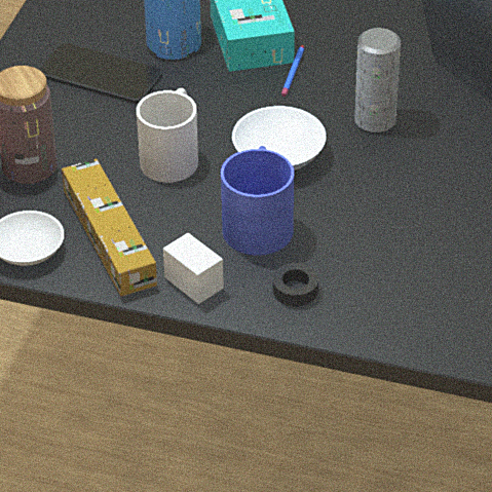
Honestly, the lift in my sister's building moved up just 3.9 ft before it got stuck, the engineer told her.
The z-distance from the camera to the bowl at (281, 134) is 7.7 ft.
